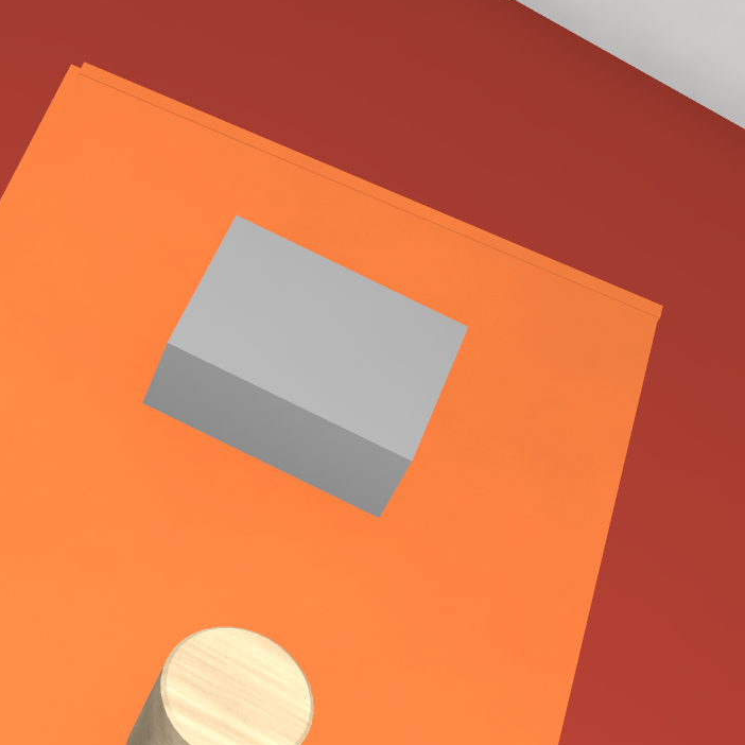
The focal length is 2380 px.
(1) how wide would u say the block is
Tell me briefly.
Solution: That'd be about 77mm.
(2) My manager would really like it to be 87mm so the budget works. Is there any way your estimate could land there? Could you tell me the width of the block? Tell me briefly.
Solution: About 77mm.
